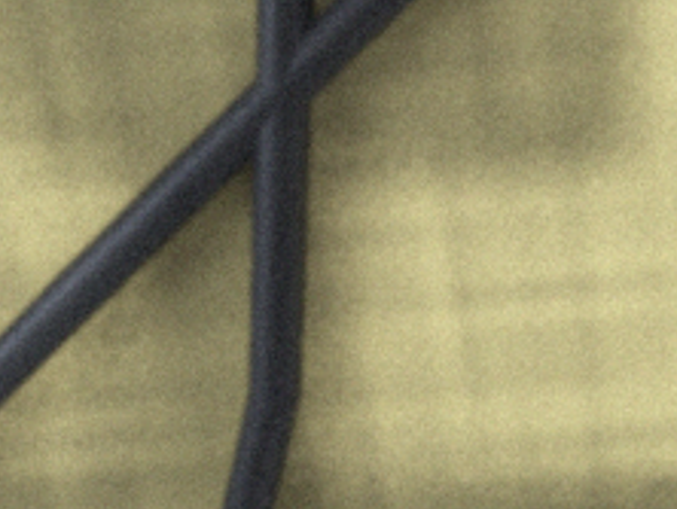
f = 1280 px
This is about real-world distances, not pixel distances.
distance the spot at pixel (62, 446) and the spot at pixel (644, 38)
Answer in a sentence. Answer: Measured point to point, the spot at pixel (62, 446) and the spot at pixel (644, 38) are 66 millimeters apart.
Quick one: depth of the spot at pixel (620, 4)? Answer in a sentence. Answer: The range from the camera to the spot at pixel (620, 4) is 104 millimeters.
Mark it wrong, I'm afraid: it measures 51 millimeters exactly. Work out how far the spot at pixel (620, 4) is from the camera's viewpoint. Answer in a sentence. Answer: The spot at pixel (620, 4) has a depth from the camera of 51 millimeters.
